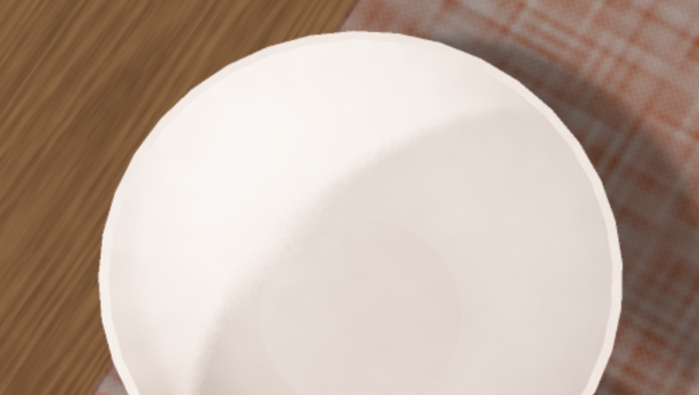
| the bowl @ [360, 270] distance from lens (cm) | 79 |
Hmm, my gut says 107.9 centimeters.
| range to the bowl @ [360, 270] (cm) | 79 |
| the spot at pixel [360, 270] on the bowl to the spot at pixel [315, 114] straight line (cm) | 5.4 |
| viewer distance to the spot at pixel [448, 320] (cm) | 78.4 |
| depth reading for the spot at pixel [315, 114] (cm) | 78.8 |
